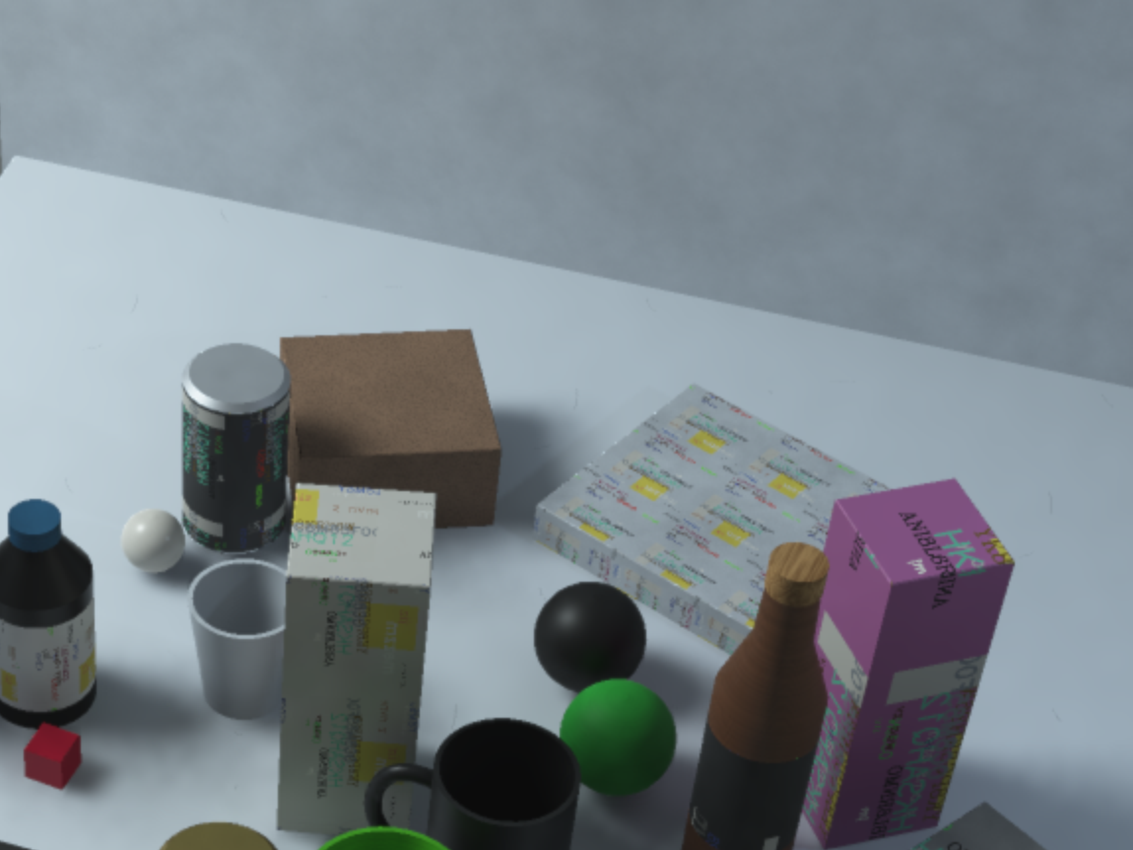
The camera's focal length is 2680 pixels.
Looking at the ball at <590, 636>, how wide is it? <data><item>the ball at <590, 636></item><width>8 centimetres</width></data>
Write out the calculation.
True size = 8.0 cm (as stated)
There's nothing to calculate: the width is 8.0 cm.
